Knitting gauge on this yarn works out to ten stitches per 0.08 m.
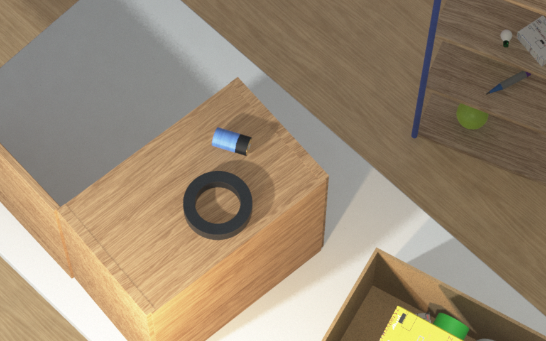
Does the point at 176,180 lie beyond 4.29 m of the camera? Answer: No.
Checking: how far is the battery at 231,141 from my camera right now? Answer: ~3.11 m.
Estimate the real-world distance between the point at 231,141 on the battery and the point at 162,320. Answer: ~0.32 m.
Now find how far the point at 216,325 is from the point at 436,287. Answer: ~0.4 m.
